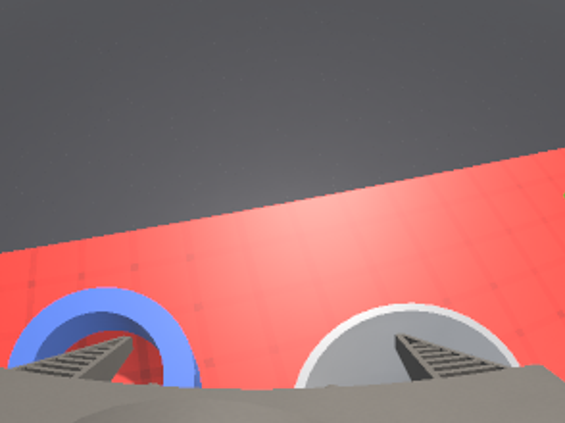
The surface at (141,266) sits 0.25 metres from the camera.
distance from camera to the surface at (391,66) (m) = 1.575
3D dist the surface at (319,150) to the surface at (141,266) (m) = 1.058
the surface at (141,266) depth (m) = 0.25
